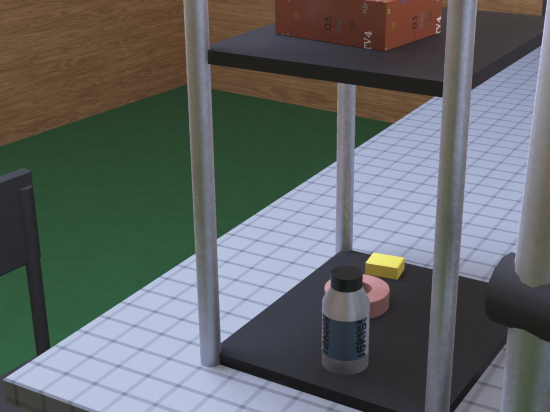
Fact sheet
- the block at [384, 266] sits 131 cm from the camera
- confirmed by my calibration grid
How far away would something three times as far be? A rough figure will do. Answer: 393 cm
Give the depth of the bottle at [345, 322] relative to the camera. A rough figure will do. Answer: 107 cm
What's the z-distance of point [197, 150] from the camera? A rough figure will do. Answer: 104 cm
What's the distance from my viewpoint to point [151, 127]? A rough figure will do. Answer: 578 cm
